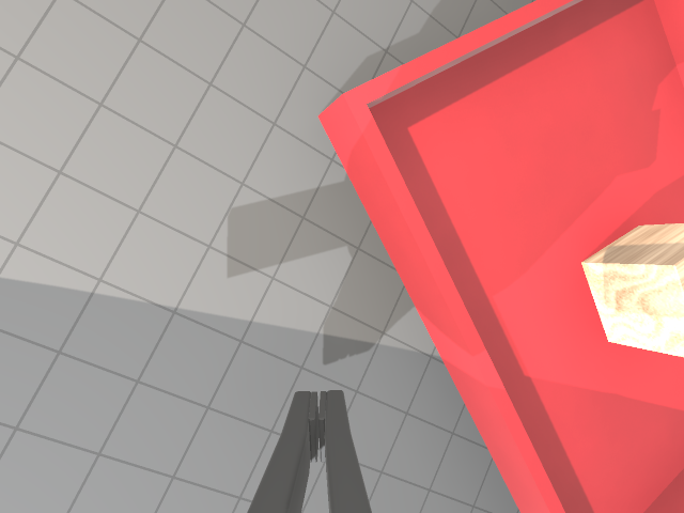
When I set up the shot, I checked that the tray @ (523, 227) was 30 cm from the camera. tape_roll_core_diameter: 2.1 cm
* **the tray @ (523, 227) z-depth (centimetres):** 30
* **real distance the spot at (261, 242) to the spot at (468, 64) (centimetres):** 17
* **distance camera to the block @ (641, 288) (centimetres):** 28.5
